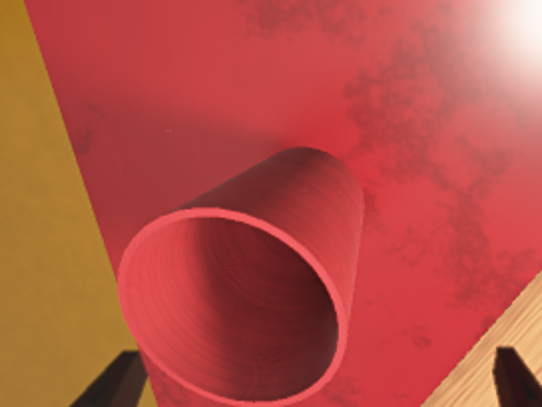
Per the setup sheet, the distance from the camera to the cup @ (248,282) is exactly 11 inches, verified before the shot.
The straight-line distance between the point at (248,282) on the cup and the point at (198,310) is 1.4 inches.
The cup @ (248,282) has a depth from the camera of 11 inches.
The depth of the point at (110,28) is 11.7 inches.
